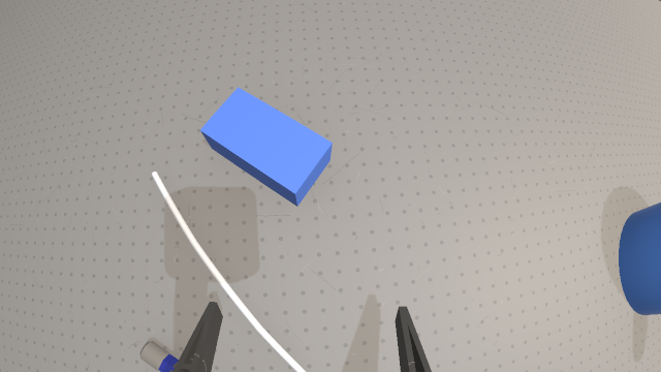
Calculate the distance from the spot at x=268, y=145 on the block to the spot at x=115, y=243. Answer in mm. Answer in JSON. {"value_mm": 92}
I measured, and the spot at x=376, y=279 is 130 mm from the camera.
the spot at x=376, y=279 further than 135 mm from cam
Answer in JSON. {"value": false}
